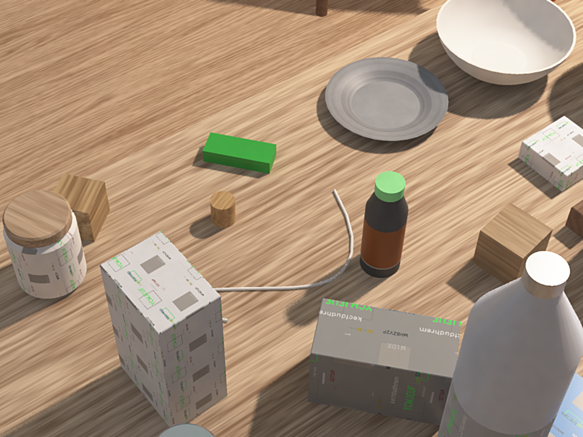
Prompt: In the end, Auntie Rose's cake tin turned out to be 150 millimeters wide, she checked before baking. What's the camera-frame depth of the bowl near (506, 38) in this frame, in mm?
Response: 1333 millimeters.

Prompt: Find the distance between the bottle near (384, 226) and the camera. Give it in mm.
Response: 1010 millimeters.

